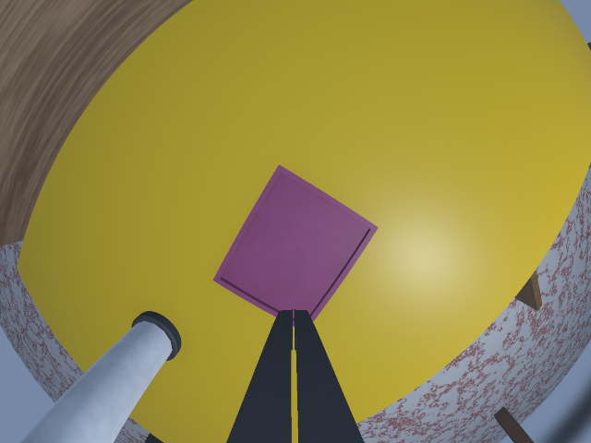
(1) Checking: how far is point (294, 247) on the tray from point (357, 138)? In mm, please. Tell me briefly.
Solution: ~160 millimetres
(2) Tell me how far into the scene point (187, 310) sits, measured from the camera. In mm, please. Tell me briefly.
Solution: That's 320 millimetres.
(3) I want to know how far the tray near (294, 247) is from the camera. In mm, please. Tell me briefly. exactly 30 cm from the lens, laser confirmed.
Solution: No need to estimate: it's 300 millimetres.
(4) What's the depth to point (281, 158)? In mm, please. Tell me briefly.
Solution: It's 289 millimetres away.
